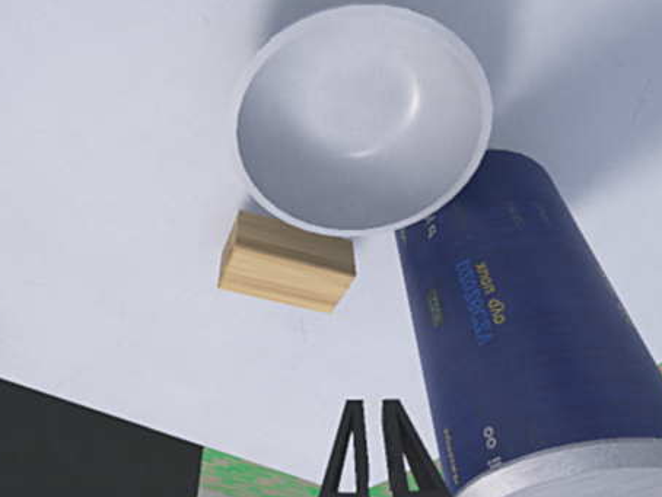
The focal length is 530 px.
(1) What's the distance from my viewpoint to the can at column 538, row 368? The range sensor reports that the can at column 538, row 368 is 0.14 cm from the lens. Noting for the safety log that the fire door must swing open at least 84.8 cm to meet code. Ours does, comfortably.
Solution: I think there's been a mix-up: it looks like 13.2 cm, not 0.14 cm.
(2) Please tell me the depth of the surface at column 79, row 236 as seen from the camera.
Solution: Approx. 22.3 cm
